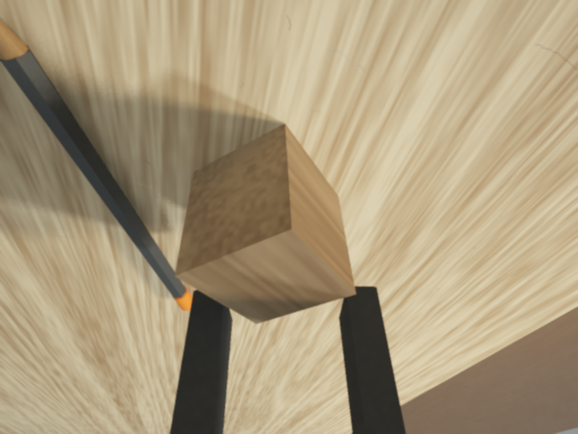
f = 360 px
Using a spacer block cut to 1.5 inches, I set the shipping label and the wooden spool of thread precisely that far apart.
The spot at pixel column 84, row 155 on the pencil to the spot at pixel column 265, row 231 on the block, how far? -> 2.4 inches.
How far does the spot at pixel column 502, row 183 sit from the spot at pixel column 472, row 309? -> 4.3 inches.
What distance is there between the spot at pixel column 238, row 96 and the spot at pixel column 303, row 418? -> 16.6 inches.
